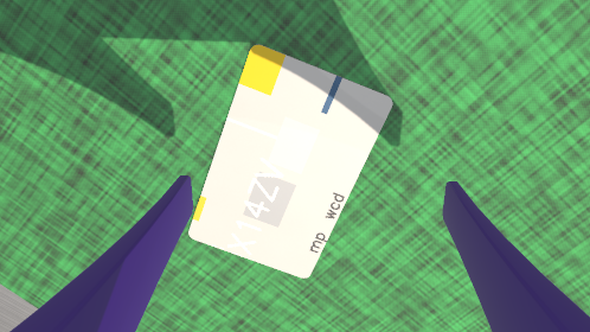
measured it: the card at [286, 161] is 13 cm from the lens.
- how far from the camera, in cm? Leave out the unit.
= 13
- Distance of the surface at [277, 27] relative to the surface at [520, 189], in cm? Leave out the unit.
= 8
